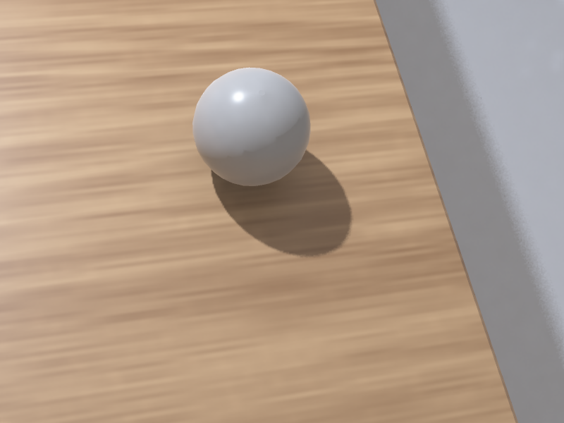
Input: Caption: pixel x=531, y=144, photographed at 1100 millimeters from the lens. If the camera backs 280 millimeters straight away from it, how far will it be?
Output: 1380 millimeters
